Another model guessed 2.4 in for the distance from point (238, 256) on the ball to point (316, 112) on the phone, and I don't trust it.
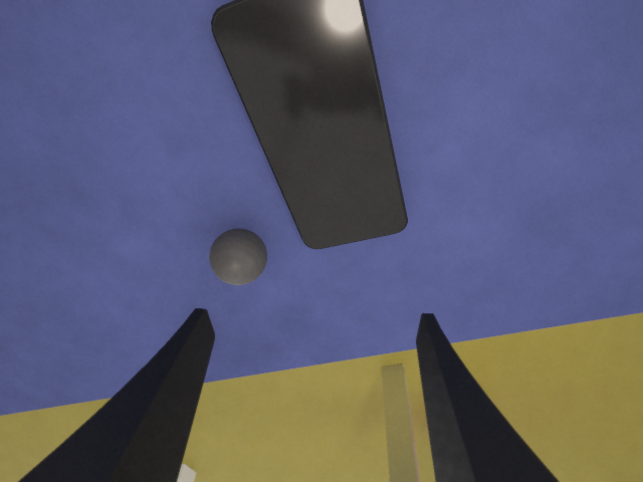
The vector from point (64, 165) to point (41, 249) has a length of 3.7 in.
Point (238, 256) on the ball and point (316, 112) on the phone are 4 in apart.
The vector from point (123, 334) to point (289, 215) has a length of 9.1 in.
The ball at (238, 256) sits 9 in from the camera.
